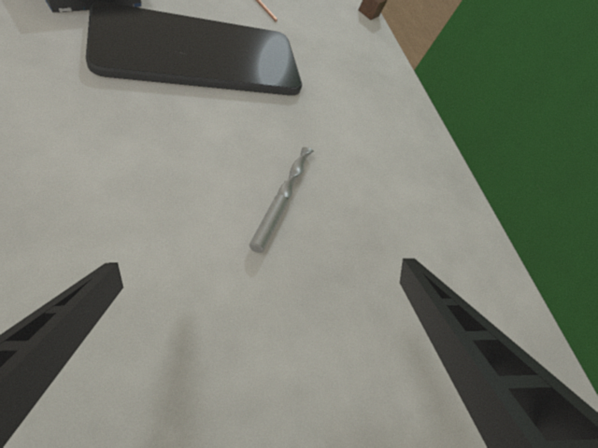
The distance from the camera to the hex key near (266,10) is 33.4 cm.
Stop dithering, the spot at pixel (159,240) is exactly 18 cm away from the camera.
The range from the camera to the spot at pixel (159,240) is 18 cm.
